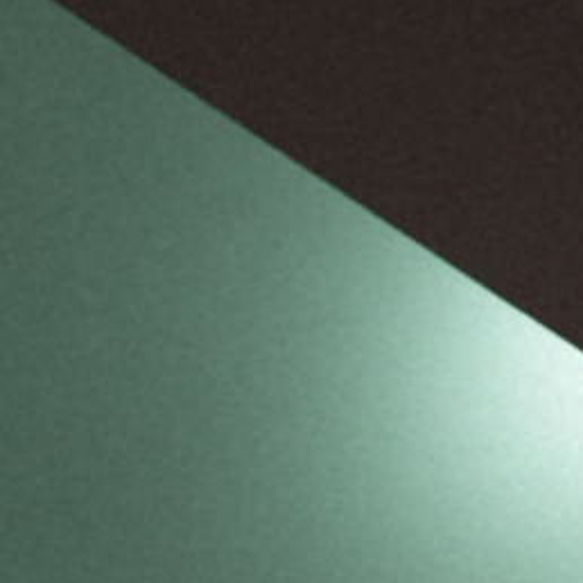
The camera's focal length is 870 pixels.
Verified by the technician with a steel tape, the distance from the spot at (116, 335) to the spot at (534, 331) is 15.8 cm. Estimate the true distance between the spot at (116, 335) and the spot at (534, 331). 15.8 cm
